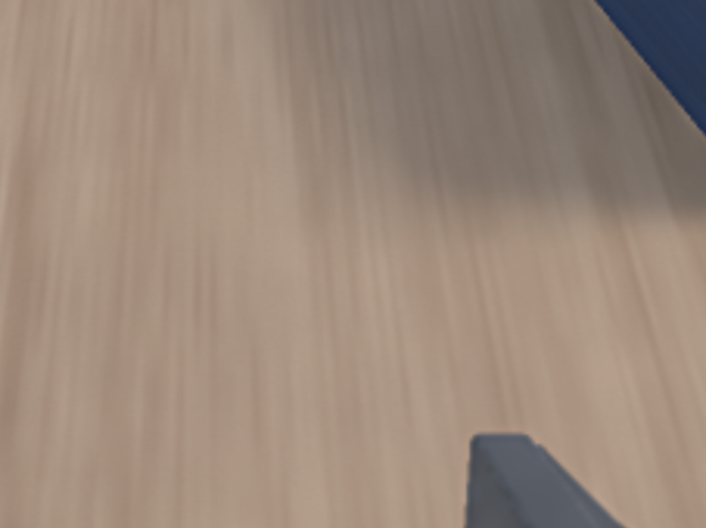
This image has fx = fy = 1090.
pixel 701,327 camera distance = 21 cm
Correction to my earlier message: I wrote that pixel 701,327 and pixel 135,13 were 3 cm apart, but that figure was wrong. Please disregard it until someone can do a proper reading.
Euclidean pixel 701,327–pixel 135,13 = 14 cm
